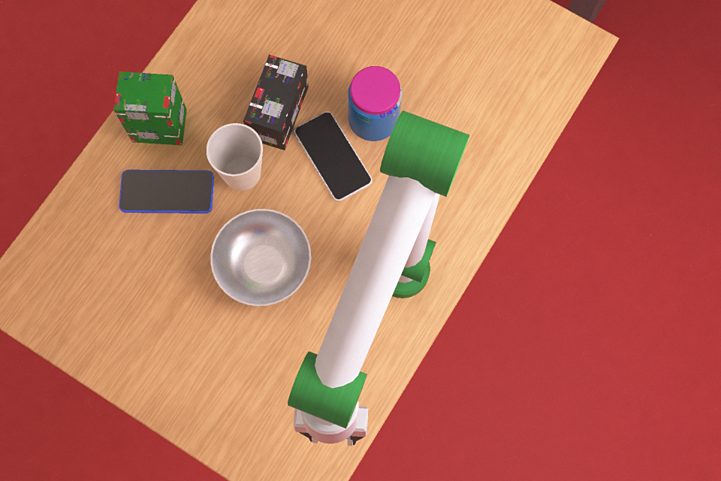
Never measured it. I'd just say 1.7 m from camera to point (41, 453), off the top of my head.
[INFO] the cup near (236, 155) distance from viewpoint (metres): 1.57
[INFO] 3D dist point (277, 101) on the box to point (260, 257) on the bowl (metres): 0.25
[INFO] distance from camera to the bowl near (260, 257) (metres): 1.54
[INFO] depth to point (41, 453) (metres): 2.34
